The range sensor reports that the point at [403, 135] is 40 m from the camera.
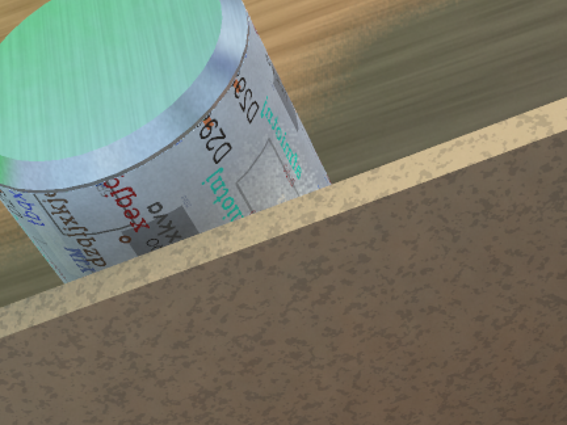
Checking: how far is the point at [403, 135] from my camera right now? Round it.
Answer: 40 m can't be right. It looks like about 40cm.
